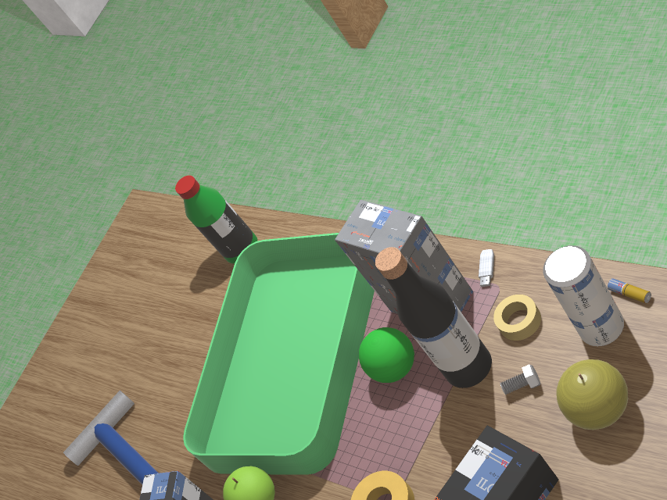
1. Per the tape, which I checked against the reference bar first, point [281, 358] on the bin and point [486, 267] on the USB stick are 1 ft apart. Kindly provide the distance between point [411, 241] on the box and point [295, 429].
about 1 ft
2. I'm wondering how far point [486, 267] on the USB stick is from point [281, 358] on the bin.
1 ft
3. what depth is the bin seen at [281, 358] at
about 5.7 ft
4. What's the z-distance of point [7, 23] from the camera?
about 13.7 ft
